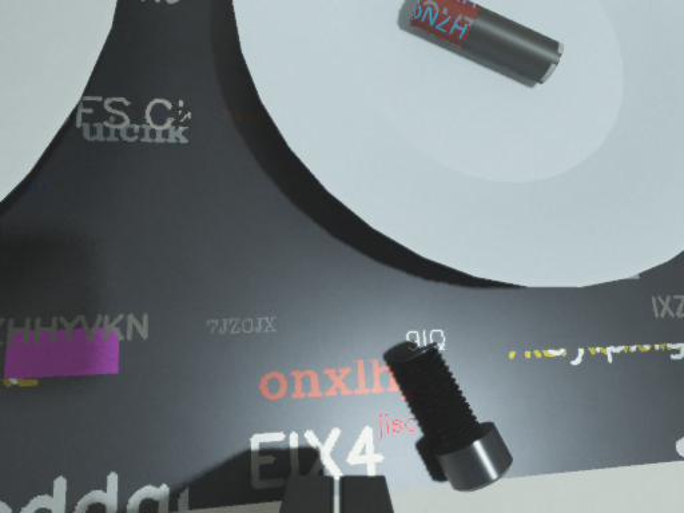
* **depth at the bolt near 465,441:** 15 centimeters.
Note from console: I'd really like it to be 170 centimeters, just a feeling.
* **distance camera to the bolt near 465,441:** 15 centimeters.
